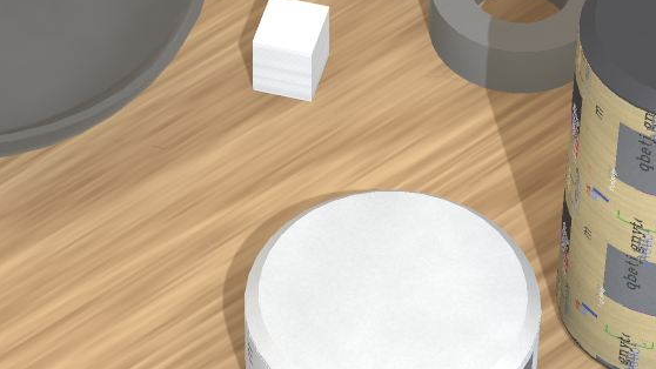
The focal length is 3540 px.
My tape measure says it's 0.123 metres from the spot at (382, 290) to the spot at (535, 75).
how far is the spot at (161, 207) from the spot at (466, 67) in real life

0.108 metres

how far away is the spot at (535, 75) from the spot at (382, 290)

0.123 metres

